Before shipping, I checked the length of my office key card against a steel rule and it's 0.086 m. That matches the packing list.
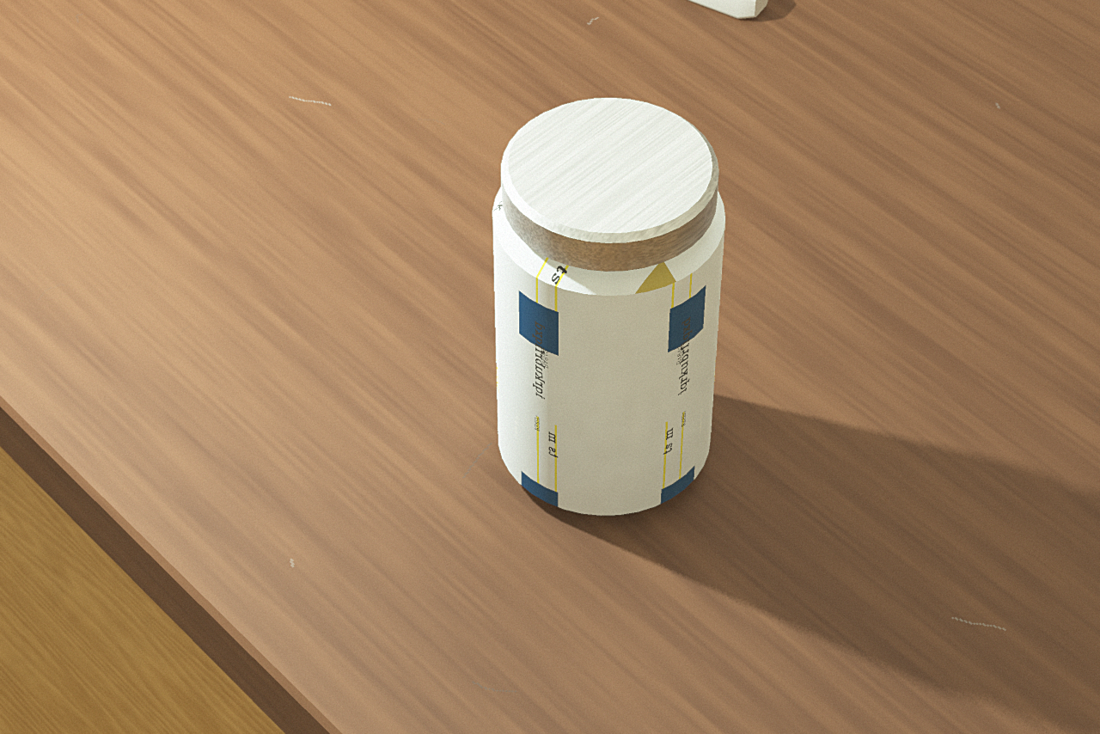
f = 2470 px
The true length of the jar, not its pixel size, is 0.132 m.
